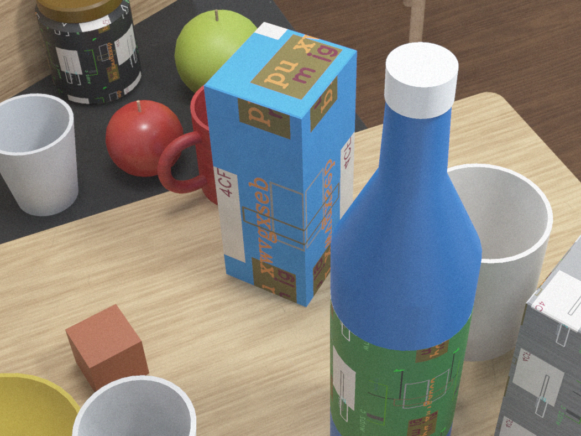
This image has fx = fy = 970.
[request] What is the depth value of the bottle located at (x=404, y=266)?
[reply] About 452 mm.
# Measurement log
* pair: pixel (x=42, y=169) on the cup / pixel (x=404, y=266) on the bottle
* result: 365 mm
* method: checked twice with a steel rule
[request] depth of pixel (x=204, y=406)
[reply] About 642 mm.
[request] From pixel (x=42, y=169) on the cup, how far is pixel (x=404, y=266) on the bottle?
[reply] 365 mm.
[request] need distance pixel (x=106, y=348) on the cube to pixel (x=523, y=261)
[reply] About 271 mm.
